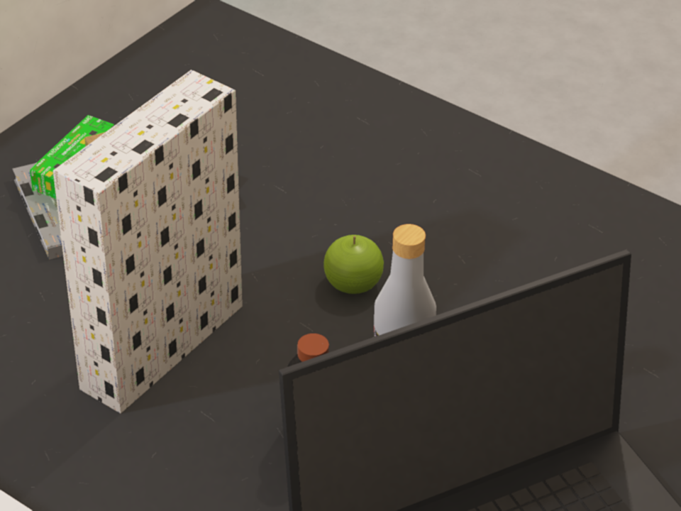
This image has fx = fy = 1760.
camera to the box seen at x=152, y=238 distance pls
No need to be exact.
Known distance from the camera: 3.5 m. 3.5 m.
